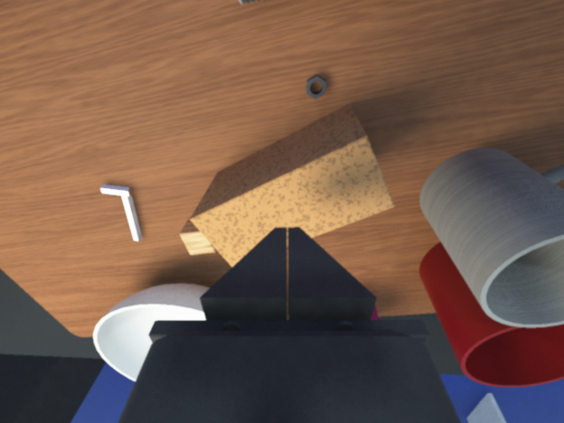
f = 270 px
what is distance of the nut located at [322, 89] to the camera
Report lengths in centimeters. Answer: 18.3 centimetres.
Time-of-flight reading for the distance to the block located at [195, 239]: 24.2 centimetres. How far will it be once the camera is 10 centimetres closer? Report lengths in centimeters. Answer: Going by the figure you gave, it's 14.2 centimetres.
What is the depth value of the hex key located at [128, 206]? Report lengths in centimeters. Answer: It's 24.9 centimetres away.
